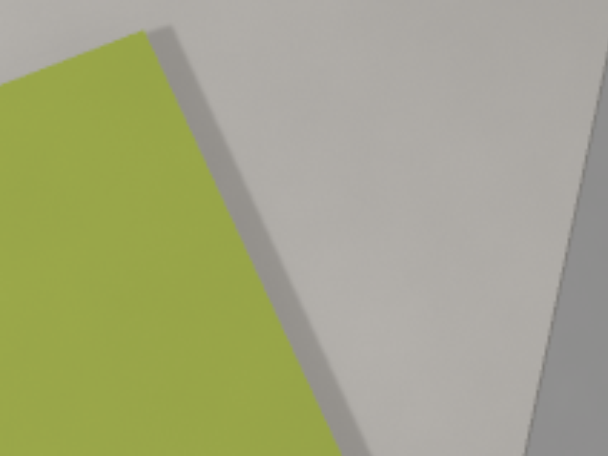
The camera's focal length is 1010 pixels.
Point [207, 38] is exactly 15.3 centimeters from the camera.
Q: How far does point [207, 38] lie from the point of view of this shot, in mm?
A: 153mm.
